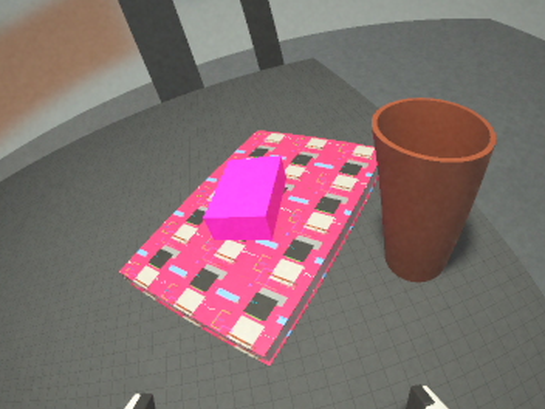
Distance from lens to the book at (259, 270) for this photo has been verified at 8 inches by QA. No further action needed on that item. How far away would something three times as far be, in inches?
24
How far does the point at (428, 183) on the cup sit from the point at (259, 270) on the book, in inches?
5
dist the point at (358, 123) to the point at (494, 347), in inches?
10
